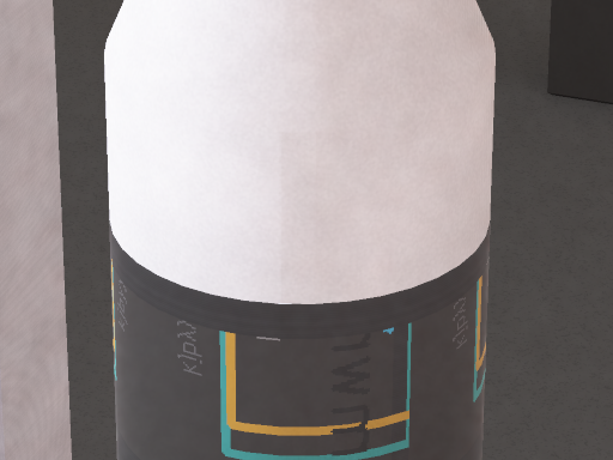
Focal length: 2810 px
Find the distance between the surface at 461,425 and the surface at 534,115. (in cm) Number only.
244.7
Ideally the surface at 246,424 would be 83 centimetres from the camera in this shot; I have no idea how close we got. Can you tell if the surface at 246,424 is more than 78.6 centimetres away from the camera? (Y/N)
N.
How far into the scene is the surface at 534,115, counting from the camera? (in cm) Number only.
299.6
